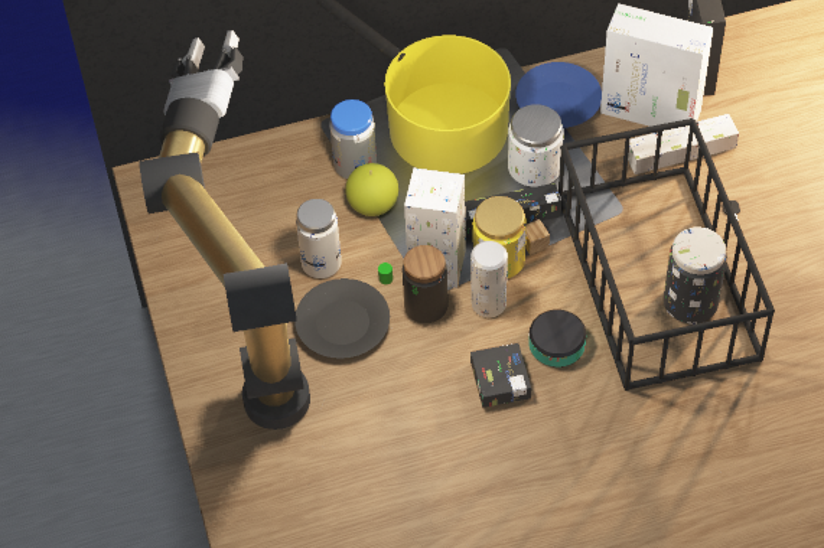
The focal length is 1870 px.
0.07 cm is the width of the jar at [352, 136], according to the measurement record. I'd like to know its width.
Roughly 0.07 metres. The 0.07 cm figure must have the wrong number or unit.
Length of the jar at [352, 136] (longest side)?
0.11 metres.
